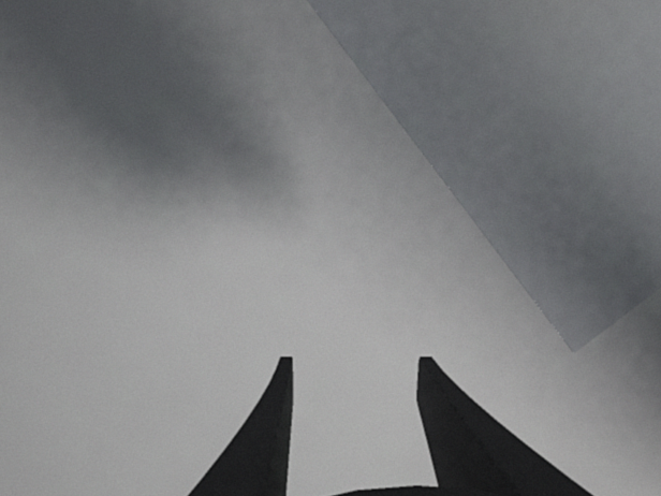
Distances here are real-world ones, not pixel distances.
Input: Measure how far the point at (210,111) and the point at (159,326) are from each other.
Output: 11cm.
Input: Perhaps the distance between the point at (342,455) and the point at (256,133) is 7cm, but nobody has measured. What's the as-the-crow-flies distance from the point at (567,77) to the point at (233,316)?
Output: 20cm.
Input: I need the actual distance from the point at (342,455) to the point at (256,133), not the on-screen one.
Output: 16cm.
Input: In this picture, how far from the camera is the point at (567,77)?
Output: 22cm.
